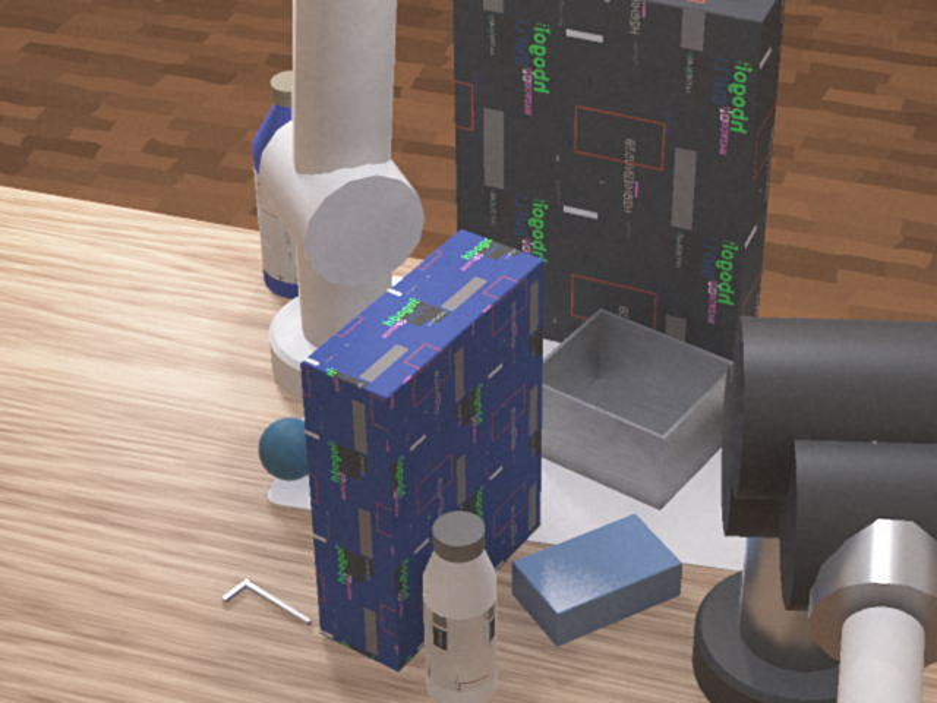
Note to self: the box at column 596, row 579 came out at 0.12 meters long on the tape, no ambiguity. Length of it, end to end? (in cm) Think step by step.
Real size = 12.0 cm (your figure)
There's nothing to calculate: the length is 12.0 cm.
